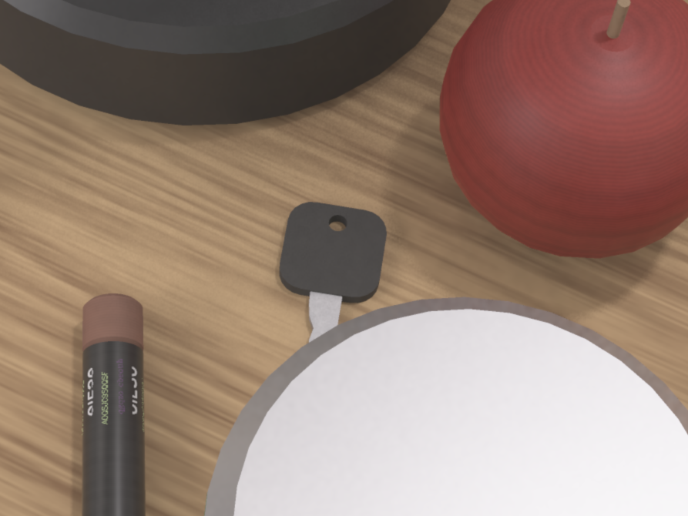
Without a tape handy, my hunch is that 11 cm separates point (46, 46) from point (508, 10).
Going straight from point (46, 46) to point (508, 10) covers 9.8 cm.
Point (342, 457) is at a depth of 23.8 cm.
